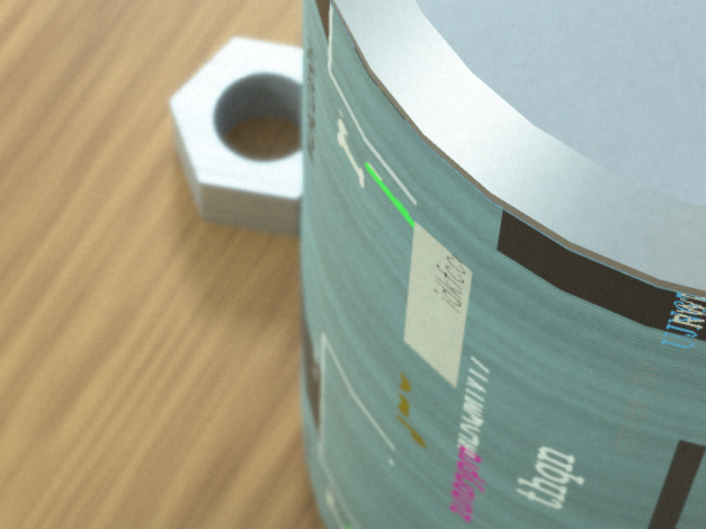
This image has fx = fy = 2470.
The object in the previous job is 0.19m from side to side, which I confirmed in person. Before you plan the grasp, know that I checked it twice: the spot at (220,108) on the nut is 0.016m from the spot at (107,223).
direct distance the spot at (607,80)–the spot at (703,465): 0.031m.
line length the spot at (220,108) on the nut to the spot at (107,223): 0.016m.
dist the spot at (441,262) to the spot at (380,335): 0.02m.
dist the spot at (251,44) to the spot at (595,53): 0.103m.
